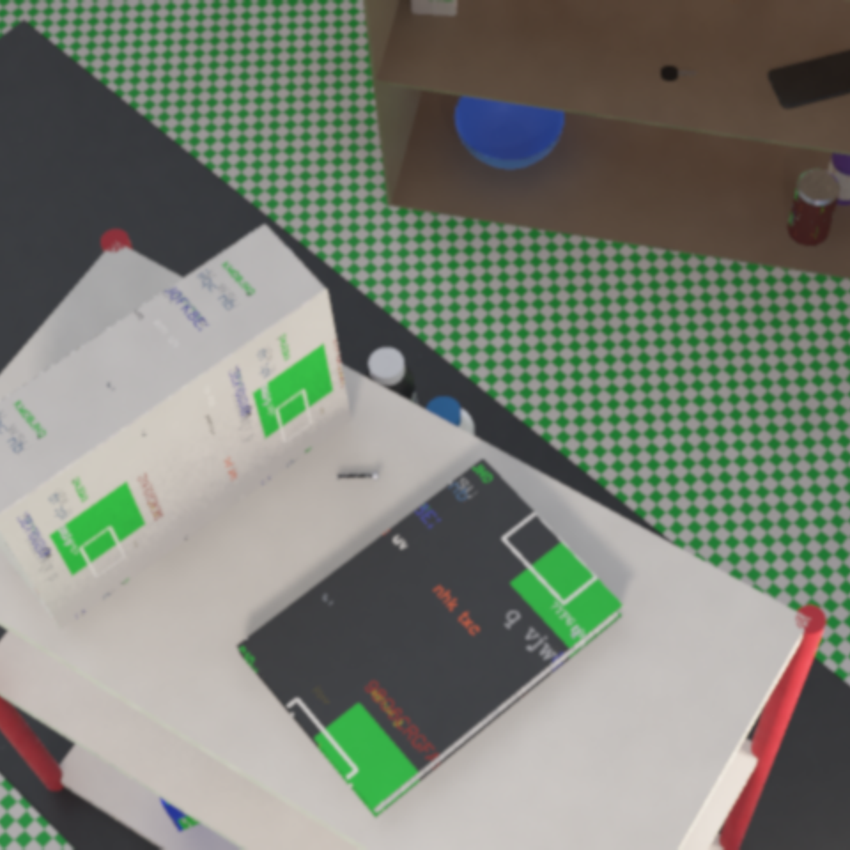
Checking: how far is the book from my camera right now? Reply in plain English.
The book is at a depth of 1014 mm.
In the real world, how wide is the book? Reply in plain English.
In reality, the book is 125 mm wide.
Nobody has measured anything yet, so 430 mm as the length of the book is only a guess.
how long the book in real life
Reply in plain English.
The overall length of the book works out to 181 mm.
